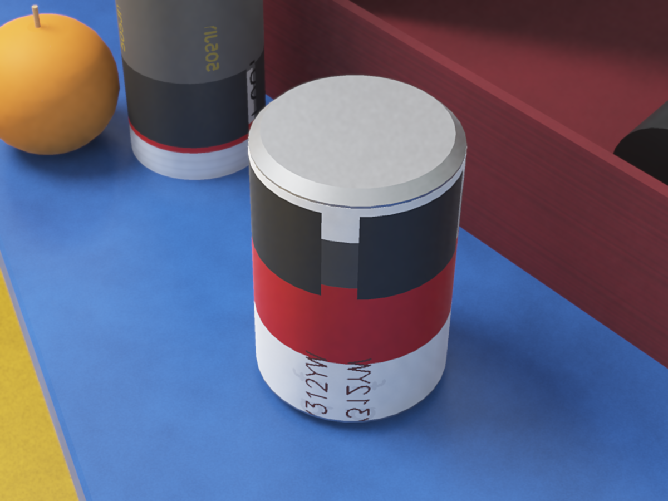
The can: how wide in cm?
7
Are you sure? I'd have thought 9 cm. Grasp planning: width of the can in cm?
7
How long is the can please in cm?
13
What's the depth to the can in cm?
42
